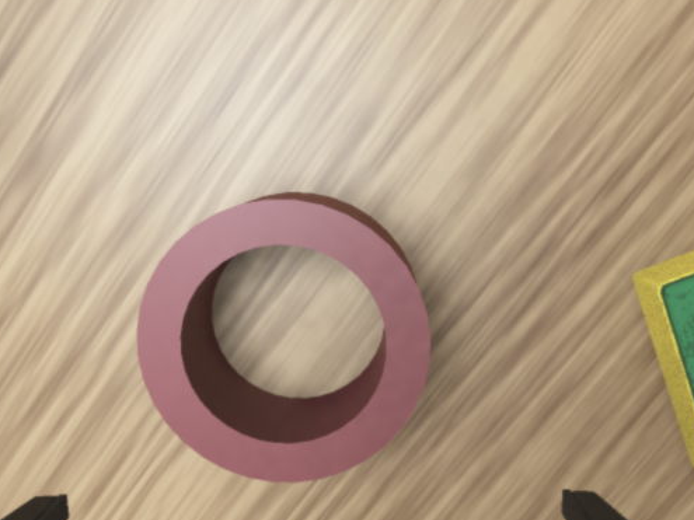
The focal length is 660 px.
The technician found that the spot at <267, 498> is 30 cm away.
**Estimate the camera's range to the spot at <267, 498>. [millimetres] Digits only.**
300

